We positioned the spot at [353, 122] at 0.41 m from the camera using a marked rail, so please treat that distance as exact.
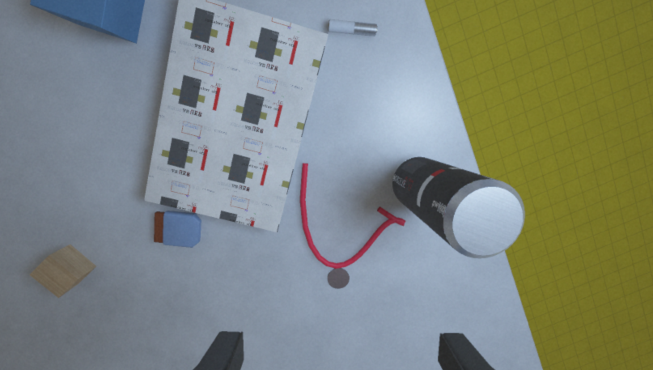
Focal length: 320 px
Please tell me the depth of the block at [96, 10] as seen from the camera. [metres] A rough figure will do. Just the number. 0.31
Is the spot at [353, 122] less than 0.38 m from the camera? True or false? false
